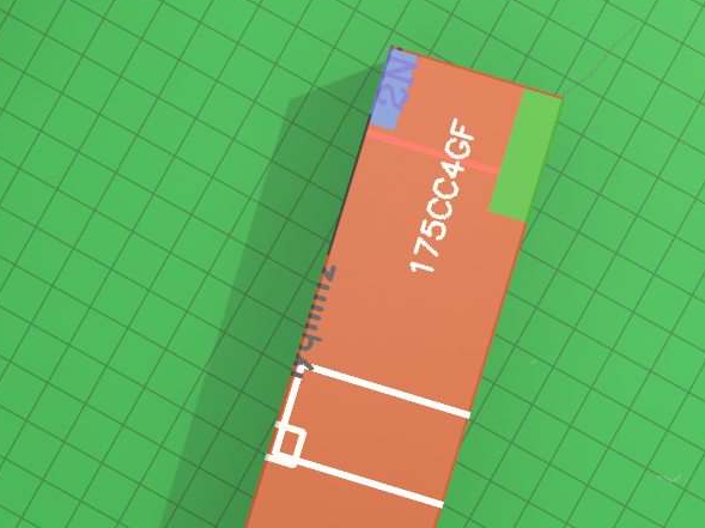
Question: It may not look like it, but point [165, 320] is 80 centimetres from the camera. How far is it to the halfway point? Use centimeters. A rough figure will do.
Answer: 40 centimetres

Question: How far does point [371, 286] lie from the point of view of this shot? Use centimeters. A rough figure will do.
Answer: 76 centimetres

